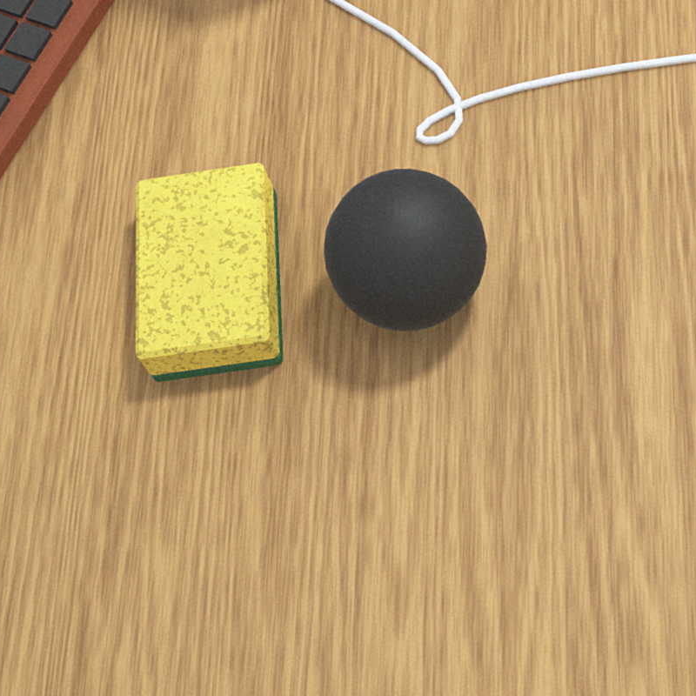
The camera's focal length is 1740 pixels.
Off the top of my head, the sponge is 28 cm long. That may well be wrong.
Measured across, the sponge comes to 6 cm.
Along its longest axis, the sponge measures 9 cm.
